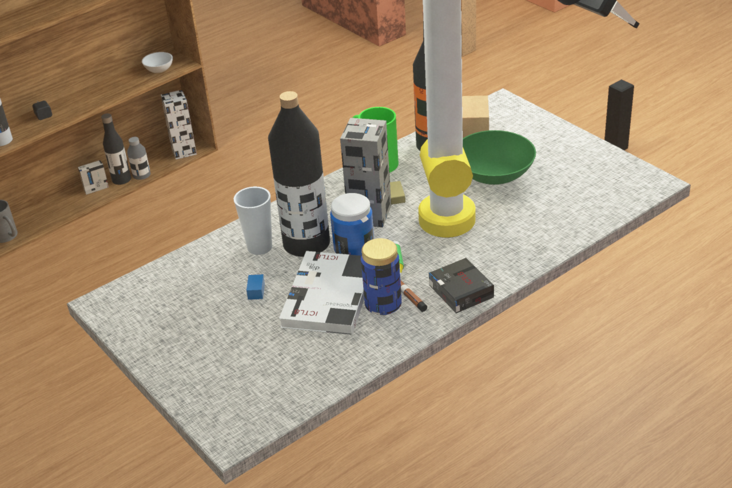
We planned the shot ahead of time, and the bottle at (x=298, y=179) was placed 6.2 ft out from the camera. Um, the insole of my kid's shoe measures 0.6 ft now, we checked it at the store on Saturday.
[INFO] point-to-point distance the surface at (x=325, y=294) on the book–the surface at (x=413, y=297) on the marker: 0.5 ft.
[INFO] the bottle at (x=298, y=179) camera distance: 6.2 ft.
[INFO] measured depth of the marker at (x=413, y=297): 6.1 ft.
